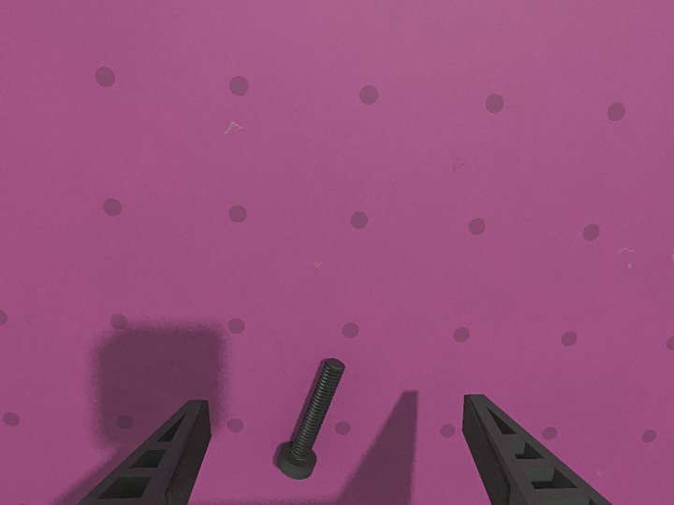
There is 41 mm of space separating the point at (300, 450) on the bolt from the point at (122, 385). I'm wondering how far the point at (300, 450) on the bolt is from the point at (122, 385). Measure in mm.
41 mm
